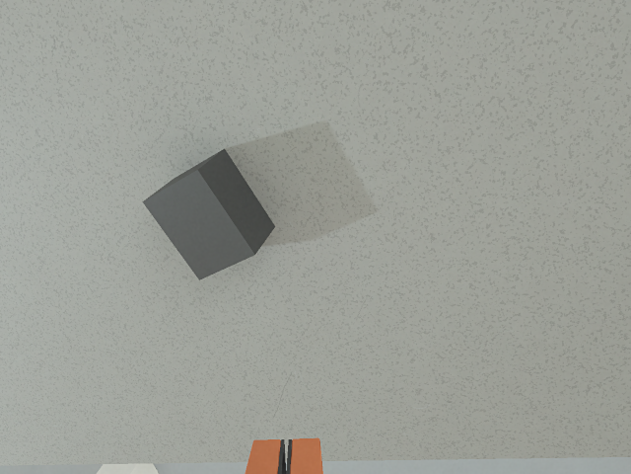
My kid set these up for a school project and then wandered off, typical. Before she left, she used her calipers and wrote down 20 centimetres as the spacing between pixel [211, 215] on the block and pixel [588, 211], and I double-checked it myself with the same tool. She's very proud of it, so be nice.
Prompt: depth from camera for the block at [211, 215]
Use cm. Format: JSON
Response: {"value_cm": 29}

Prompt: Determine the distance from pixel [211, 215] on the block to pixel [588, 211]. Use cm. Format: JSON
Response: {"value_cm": 20}

